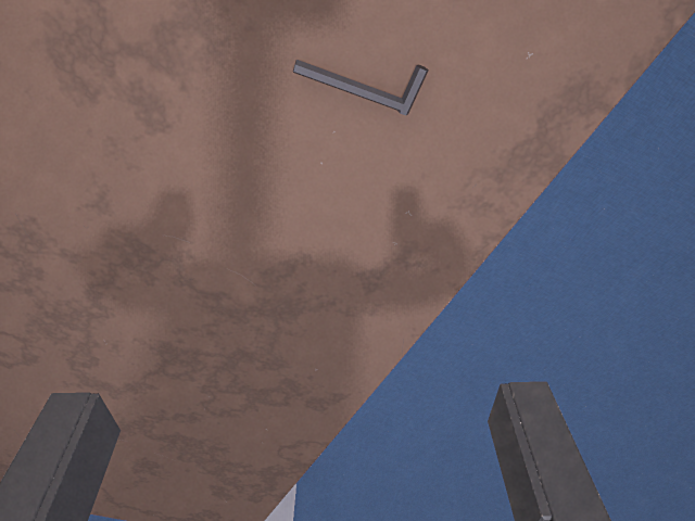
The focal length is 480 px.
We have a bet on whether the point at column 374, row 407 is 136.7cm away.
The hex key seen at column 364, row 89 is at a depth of 29.7cm.
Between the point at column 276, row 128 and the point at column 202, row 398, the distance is 33.4cm.
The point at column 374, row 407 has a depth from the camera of 182.2cm.
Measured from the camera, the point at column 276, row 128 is 32.1cm away.
